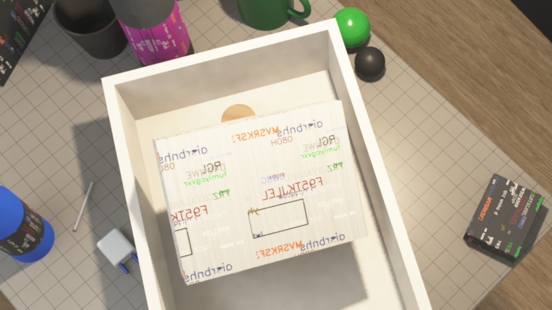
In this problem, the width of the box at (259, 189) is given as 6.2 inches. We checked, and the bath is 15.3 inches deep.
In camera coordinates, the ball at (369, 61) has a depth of 33 inches.
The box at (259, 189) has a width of 6.2 inches.
